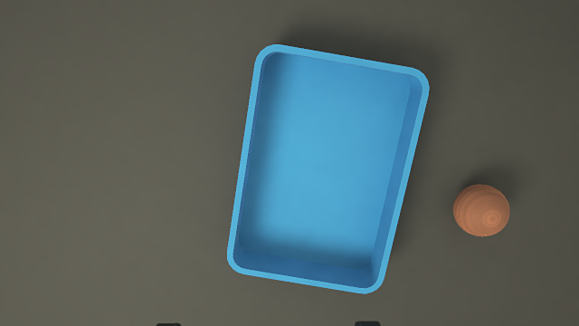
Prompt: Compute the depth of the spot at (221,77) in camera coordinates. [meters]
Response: 0.347

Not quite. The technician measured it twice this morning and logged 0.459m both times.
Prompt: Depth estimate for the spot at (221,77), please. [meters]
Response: 0.459

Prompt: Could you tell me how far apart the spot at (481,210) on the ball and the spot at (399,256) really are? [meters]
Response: 0.116

